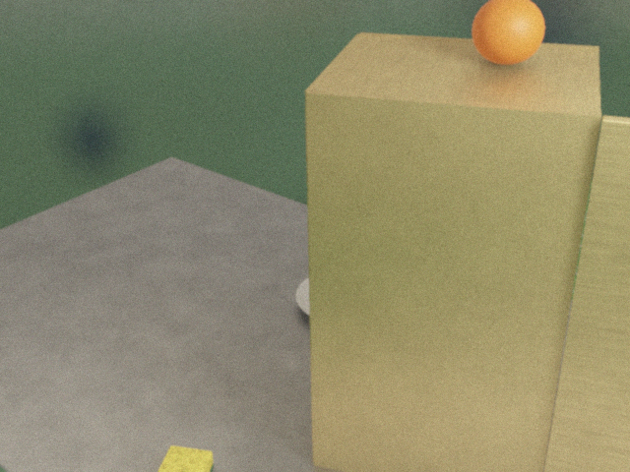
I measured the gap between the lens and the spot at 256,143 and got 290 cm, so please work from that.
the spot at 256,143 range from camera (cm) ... 290
